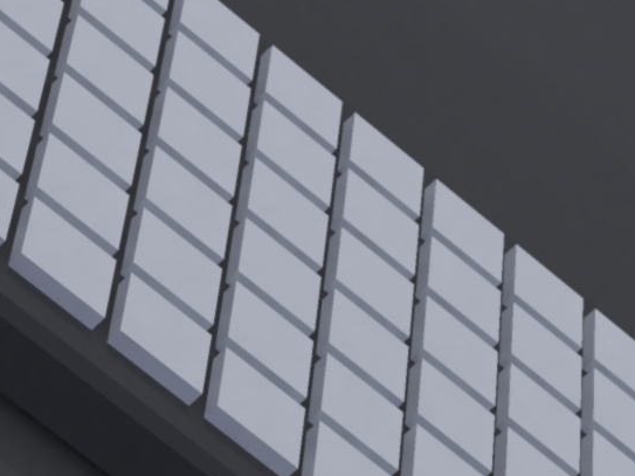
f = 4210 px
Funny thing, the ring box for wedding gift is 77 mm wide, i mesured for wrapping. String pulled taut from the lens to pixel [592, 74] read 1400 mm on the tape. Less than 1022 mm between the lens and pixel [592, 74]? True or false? false
